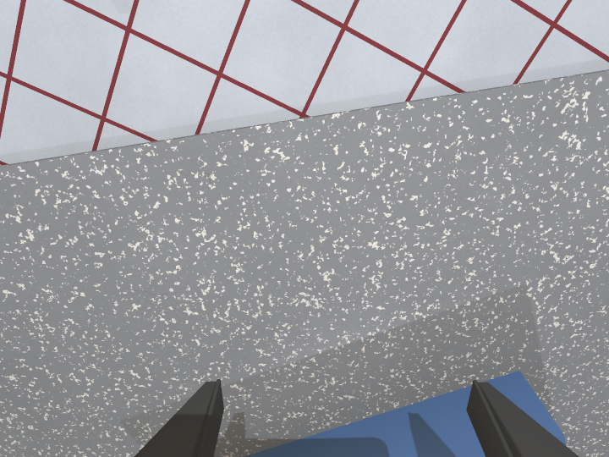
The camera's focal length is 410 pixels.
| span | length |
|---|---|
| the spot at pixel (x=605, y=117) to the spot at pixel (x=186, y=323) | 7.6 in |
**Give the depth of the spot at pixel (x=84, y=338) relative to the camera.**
The camera is 7.6 in from the spot at pixel (x=84, y=338).

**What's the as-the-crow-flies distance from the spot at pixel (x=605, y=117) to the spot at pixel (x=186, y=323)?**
Using the given value, 7.6 in.

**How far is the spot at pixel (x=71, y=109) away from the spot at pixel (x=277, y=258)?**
I get 3.8 in.

